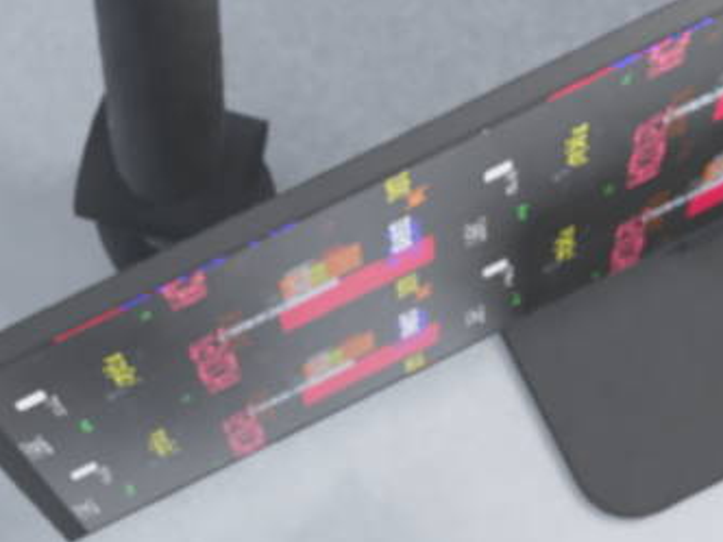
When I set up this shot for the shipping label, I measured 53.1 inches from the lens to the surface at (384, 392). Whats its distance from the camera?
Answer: 53.1 inches
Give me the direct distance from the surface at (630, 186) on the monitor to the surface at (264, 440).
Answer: 7.2 inches
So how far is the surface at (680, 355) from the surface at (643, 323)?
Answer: 0.7 inches
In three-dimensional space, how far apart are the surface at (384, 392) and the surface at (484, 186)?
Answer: 13.5 inches
